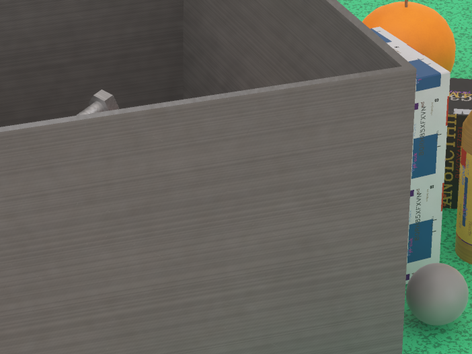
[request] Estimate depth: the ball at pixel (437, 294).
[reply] About 1.71 metres
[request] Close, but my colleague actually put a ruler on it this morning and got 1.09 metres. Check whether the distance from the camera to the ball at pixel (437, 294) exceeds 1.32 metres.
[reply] No
